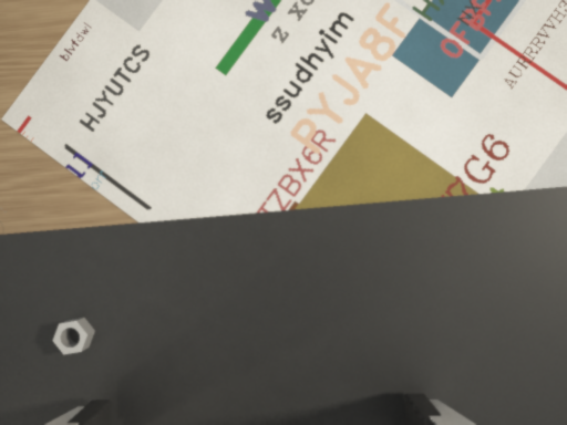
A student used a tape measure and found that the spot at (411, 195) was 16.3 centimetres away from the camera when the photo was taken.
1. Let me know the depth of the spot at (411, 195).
16.3 centimetres.
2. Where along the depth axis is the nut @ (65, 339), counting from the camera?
About 16.1 centimetres.
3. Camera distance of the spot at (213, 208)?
About 16.5 centimetres.
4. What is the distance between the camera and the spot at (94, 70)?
About 16.8 centimetres.
